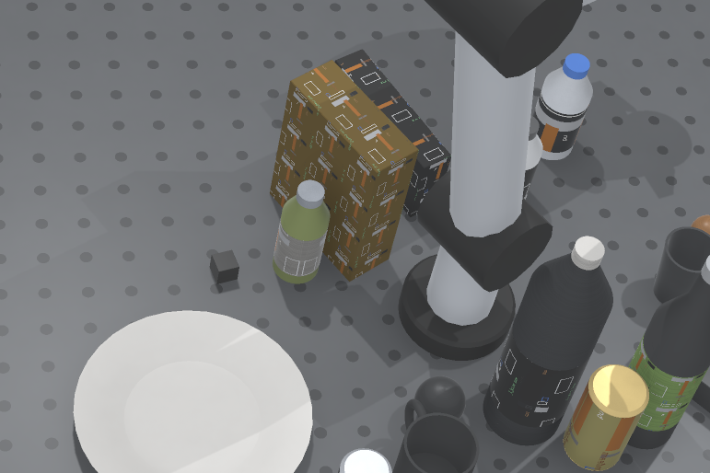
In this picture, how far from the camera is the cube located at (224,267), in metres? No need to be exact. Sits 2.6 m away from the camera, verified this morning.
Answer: 2.6
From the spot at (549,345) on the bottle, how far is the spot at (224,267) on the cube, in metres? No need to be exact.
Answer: 0.5
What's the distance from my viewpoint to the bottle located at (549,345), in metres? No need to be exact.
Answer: 2.4
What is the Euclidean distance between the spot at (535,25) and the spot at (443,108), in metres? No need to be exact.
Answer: 0.9
